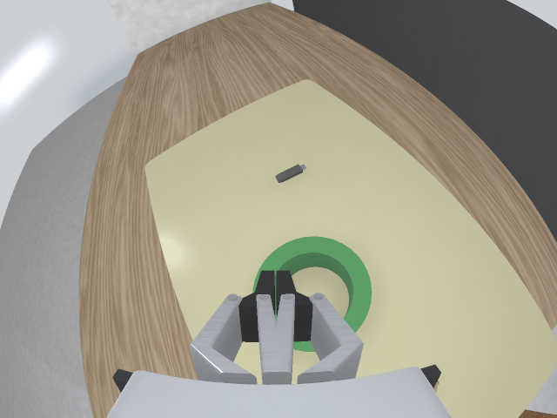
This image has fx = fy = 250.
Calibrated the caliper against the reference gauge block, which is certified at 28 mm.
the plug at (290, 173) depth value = 336 mm.
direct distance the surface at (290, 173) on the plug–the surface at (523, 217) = 363 mm.
